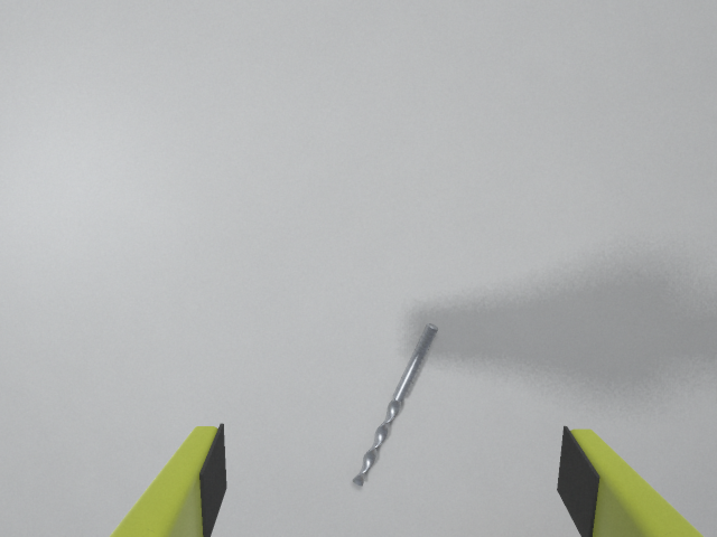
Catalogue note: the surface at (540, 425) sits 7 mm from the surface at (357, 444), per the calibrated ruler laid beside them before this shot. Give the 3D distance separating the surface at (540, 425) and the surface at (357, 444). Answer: Roughly 7 cm. The 7 mm figure must have the wrong number or unit.
